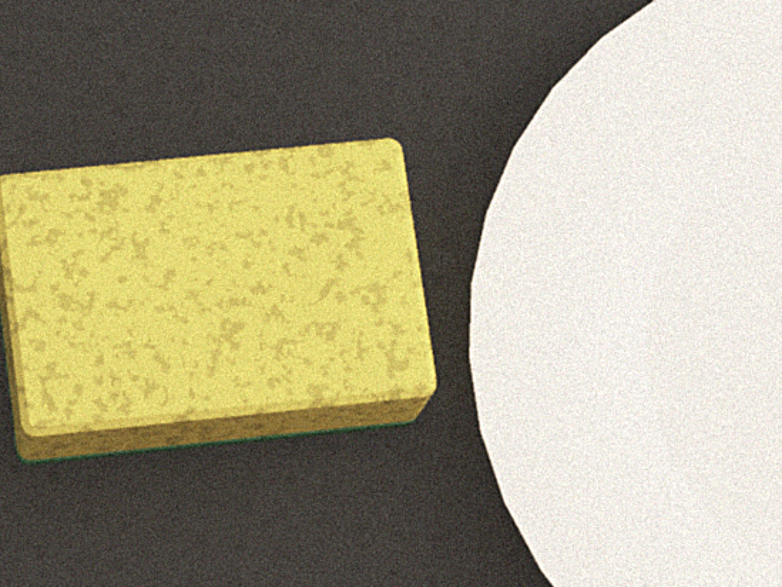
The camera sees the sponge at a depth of 87.6 cm.
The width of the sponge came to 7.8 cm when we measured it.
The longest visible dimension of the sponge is 11.2 cm.
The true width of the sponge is 7.8 cm.
